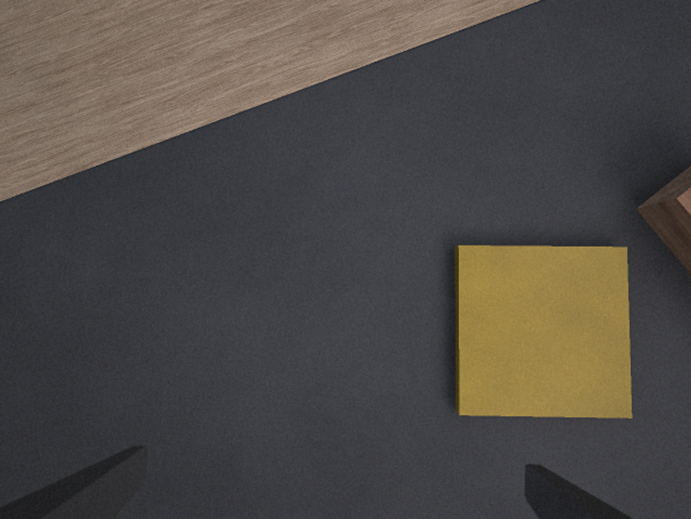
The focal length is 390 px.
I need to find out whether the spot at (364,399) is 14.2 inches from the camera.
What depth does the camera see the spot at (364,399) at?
6.9 inches
